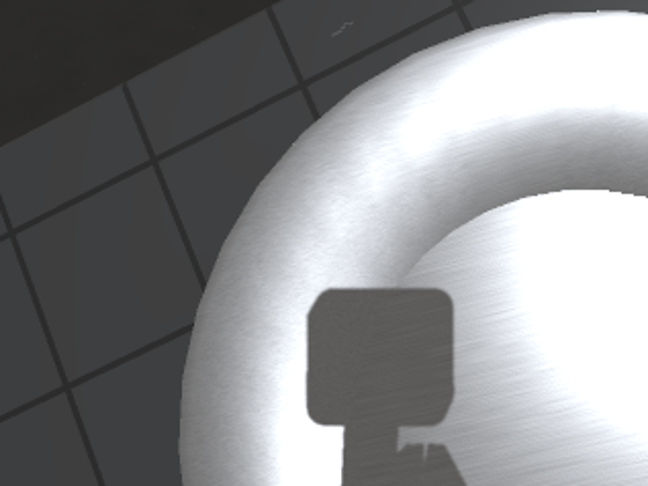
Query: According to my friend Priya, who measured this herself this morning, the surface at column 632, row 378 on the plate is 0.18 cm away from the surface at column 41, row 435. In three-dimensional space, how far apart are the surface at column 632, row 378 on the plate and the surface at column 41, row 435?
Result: It looks closer to 0.178 m, so I'd double-check that 0.18 cm.
